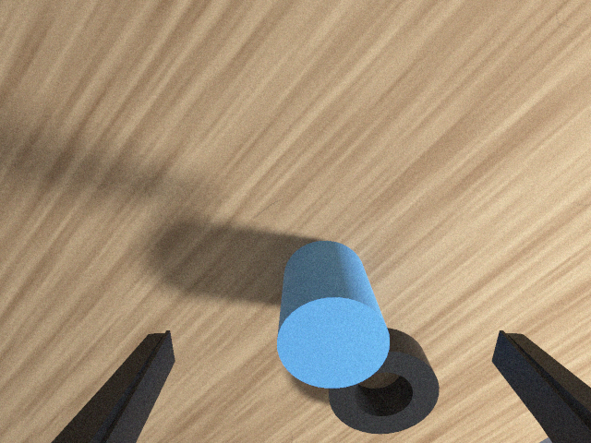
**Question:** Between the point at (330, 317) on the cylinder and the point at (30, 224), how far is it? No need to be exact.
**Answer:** 16 cm

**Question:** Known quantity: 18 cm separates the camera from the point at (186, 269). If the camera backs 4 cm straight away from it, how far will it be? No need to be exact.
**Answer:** 22 cm

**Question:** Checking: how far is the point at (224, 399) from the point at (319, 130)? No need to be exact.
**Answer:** 18 cm

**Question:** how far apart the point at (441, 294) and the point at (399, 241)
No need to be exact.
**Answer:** 4 cm

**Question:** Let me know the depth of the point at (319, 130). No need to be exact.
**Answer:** 15 cm

